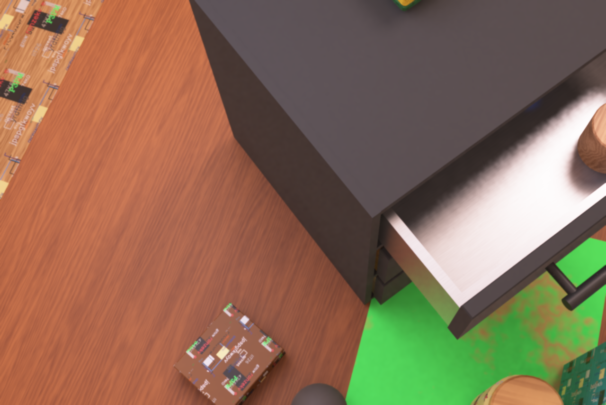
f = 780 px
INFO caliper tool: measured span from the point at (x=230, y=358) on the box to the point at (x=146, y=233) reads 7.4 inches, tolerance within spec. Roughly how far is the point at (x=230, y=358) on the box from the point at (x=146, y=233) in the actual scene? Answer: 7.4 inches.
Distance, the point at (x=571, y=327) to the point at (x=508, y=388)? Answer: 7.3 inches.
